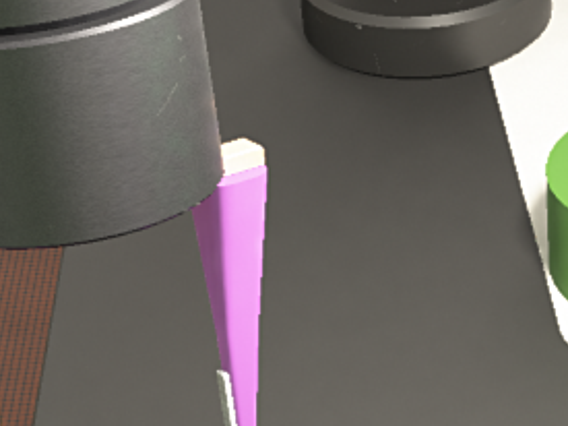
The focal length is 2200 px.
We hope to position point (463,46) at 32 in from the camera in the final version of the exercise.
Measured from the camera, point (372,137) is 41.3 in away.
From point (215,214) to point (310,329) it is 11.6 in.
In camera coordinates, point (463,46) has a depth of 42.4 in.
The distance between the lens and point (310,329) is 36.3 in.
